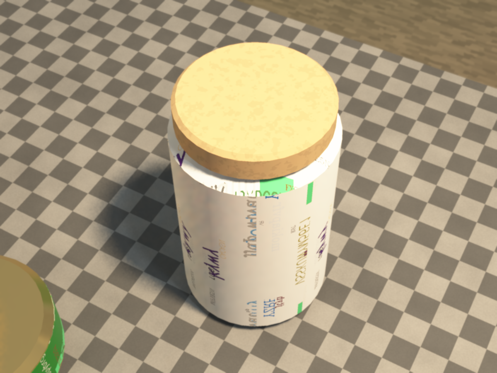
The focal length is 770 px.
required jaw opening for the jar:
2.9 inches
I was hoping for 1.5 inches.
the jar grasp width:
2.9 inches
